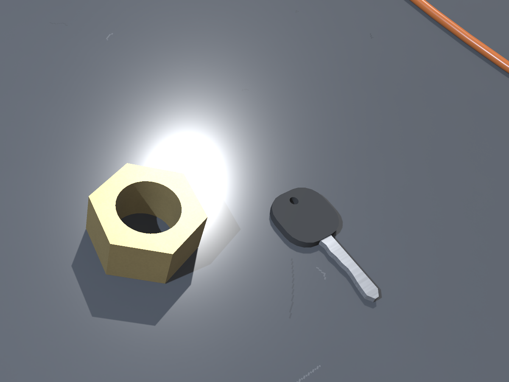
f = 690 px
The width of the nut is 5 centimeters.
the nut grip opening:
5 centimeters
